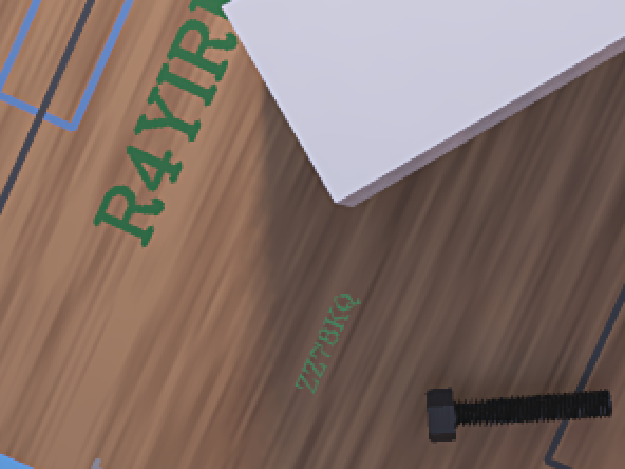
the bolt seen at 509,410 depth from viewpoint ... 8 inches
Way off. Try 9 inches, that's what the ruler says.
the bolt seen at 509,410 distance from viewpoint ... 9 inches
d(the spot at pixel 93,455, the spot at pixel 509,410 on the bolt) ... 4 inches
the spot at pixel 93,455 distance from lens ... 10 inches
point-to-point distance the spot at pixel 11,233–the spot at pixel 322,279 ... 3 inches
